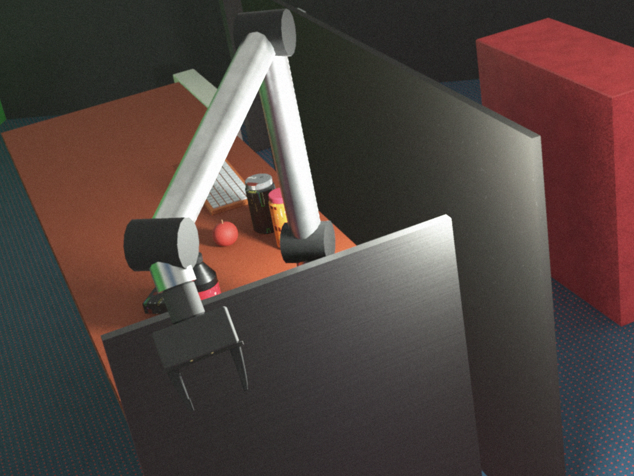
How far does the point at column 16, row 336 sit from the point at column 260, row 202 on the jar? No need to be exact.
roughly 1.9 metres
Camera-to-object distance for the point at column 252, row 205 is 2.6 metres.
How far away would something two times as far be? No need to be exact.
5.2 metres
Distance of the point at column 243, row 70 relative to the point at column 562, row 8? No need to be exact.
roughly 4.1 metres
